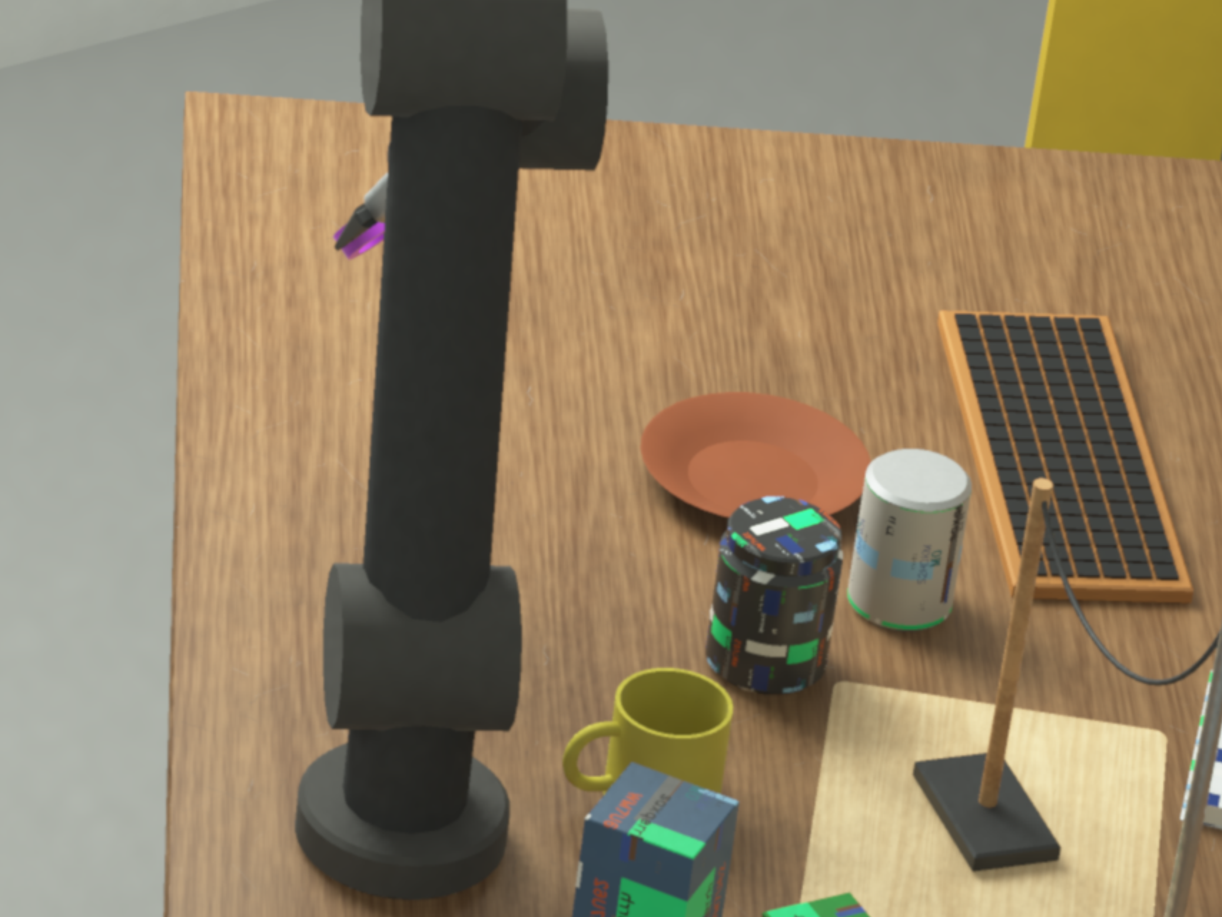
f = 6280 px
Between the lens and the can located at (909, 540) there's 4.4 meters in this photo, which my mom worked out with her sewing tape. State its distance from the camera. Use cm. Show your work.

Depth = 440.0 cm (given)
Answer: 440.0 cm
